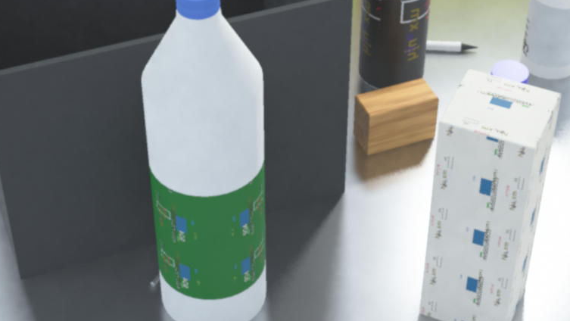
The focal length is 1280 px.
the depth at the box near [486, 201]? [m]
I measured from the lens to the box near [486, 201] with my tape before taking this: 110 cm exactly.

1.1 meters

